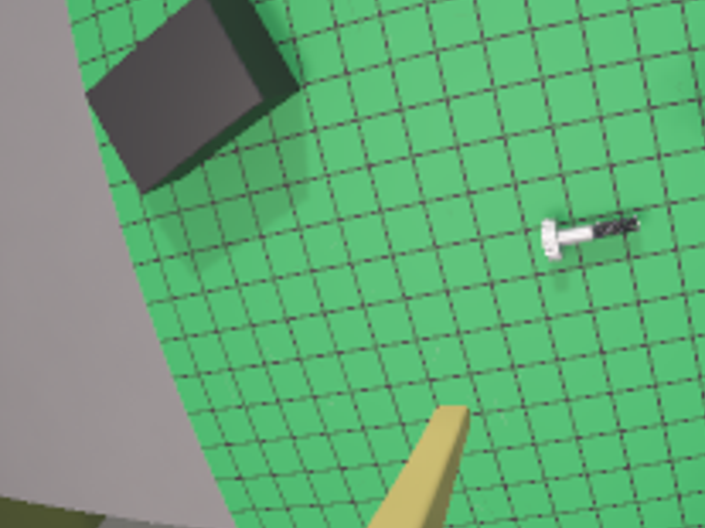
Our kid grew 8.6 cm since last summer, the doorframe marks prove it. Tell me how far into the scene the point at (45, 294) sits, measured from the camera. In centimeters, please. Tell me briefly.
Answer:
I'd say 47.8 cm.
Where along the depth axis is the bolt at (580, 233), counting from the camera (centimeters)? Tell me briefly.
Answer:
I'd estimate 34.2 cm.
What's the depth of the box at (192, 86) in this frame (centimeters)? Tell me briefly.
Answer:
The depth is 35.2 cm.
